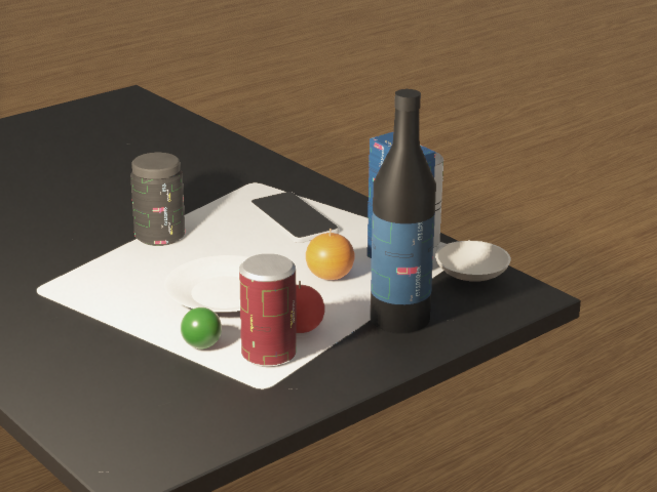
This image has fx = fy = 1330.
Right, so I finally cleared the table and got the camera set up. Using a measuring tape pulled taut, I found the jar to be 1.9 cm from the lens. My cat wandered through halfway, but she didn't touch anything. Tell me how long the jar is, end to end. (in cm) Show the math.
1.9 cm can't be right, so I'll go by the picture.
Depth: about 184.6 cm
Edge pixels: (155, 152), (160, 245)
Size in the image = sqrt((160 - 155)^2 + (245 - 152)^2) = 93 px
Physical size = depth * size in the image / focal length = 184.6 * 93 / 1330 = 12.9 cm
